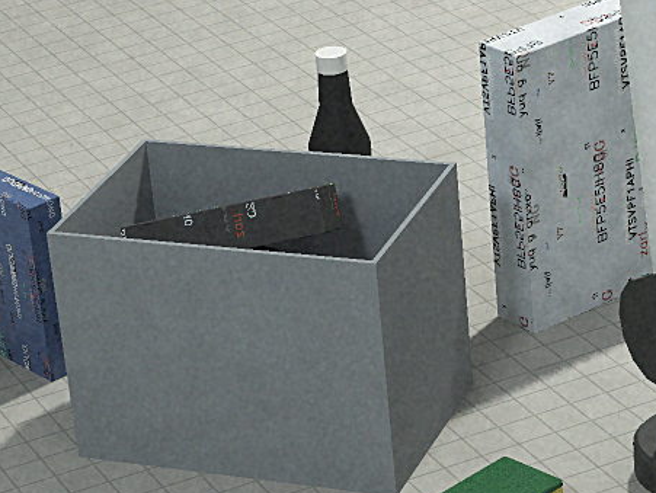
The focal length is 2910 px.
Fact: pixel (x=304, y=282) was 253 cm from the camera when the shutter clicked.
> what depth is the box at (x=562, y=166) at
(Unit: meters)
The depth is 2.8m.
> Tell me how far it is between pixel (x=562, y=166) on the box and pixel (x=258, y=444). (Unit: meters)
Straight line: 0.42m.
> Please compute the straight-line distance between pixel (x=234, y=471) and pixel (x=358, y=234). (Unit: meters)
It comes to 0.26m.
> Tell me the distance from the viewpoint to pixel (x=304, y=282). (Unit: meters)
That's given as 2.53m.
